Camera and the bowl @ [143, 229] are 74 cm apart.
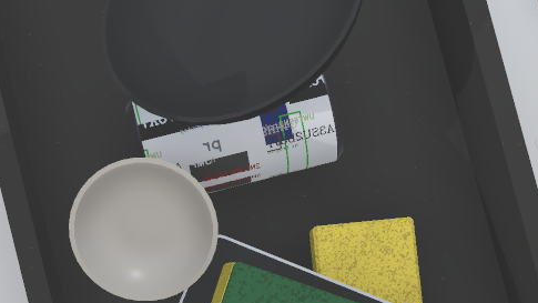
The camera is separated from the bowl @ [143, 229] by 74 cm.
